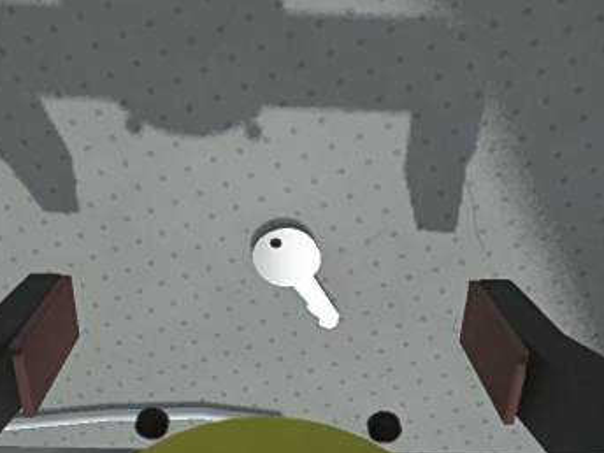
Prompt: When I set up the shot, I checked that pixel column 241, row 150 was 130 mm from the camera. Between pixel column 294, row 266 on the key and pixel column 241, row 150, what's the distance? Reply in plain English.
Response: 39 mm

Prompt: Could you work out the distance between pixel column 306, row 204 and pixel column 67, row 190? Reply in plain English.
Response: 71 mm

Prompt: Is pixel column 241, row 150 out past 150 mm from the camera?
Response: no

